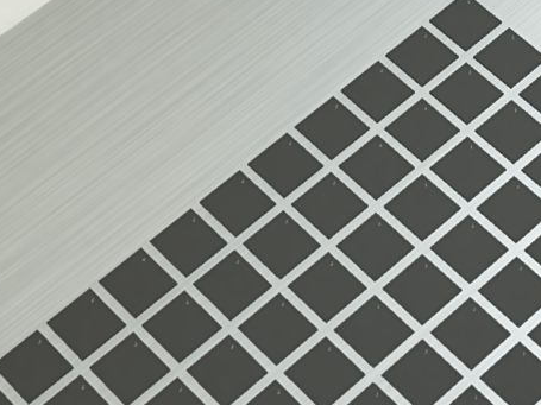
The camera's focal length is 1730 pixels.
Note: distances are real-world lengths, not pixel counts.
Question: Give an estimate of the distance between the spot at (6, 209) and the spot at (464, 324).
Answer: approx 5.4 inches

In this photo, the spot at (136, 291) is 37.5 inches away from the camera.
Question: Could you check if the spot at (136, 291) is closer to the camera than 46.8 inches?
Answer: Yes

